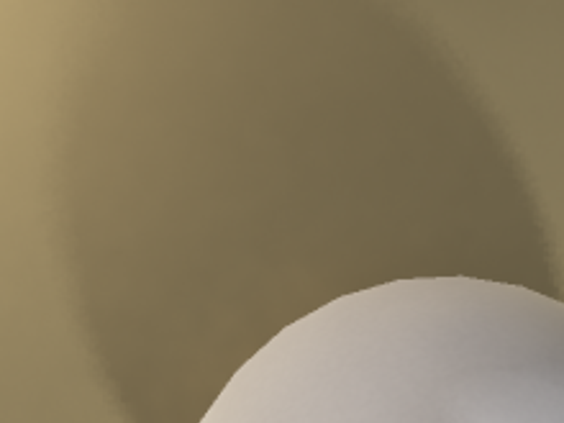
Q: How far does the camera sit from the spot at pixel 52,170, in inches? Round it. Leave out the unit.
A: 8
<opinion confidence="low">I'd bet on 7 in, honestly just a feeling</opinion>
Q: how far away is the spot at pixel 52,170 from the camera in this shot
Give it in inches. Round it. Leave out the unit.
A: 8
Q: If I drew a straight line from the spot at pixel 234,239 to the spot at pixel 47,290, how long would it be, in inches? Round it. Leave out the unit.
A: 1
